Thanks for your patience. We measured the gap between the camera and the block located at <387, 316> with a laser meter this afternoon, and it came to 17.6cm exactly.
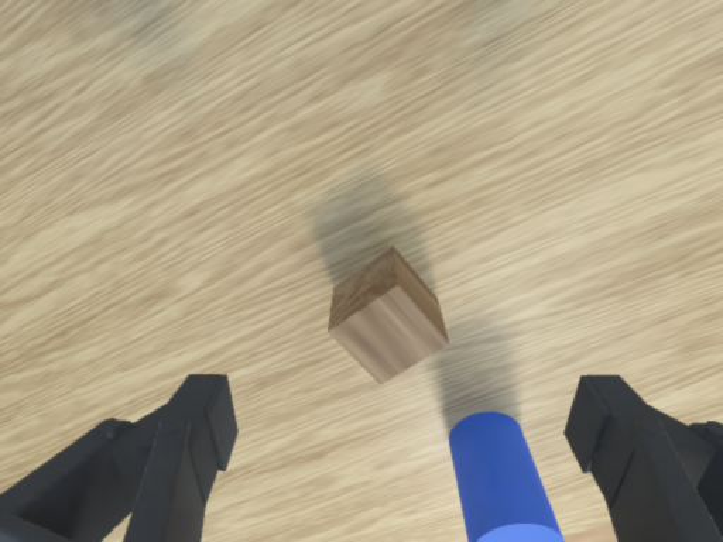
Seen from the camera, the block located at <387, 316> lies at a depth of 17.6cm.
